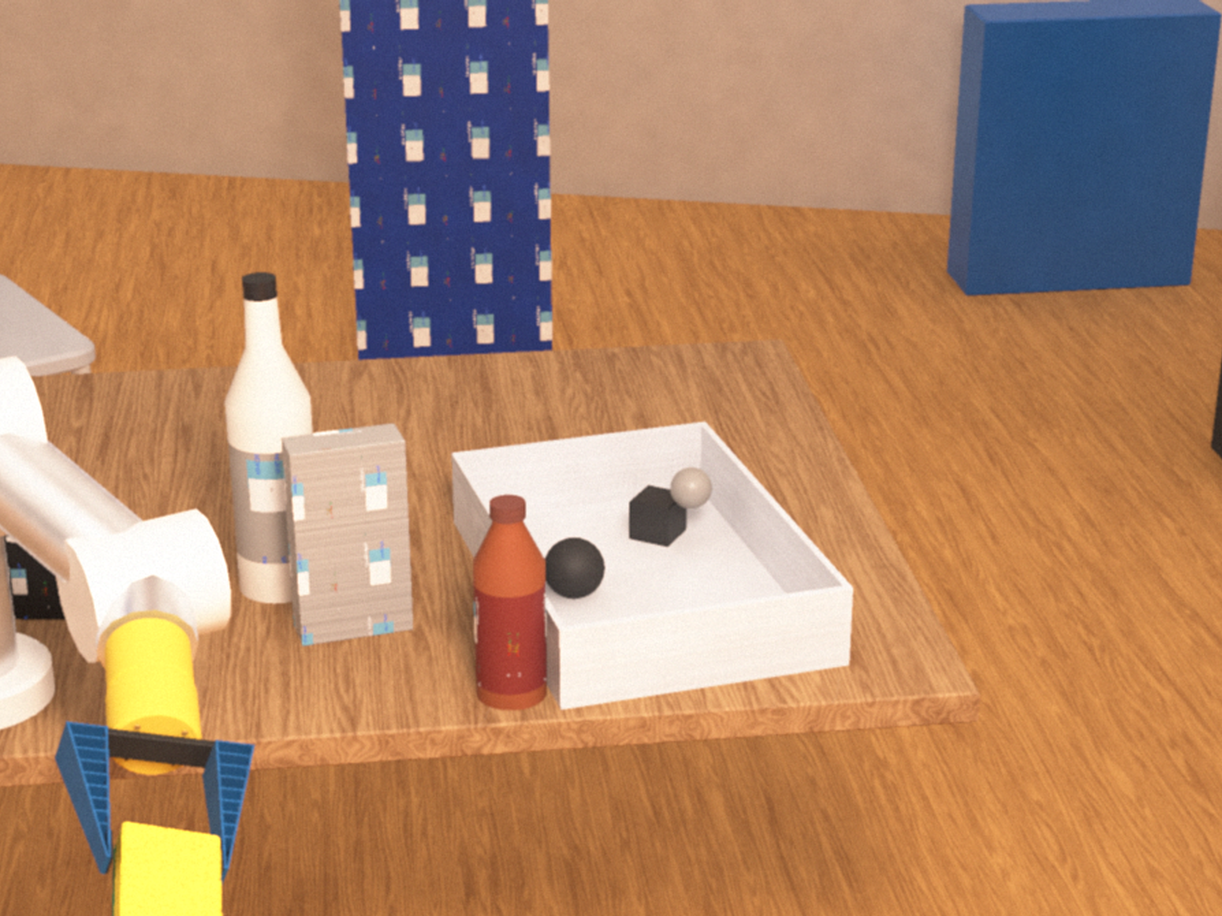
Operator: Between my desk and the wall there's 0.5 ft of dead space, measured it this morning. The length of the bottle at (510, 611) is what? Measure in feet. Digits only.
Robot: 0.6
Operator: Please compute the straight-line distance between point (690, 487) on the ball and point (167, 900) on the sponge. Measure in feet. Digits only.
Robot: 2.6
